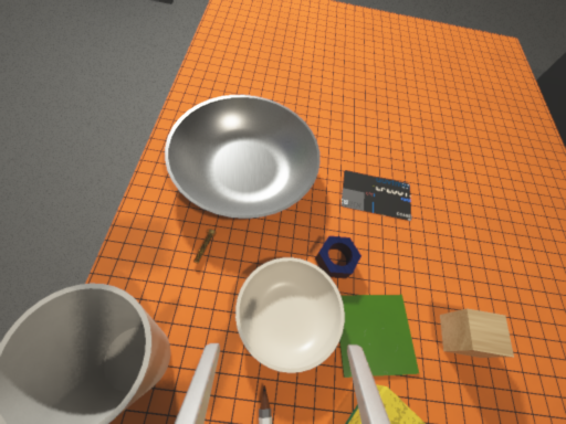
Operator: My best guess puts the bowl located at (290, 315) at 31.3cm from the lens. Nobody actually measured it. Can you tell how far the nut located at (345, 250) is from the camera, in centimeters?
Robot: 30.6
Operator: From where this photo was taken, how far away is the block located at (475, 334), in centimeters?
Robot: 25.1
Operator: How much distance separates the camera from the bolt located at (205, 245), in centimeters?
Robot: 29.3
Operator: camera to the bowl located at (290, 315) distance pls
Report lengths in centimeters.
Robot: 27.5
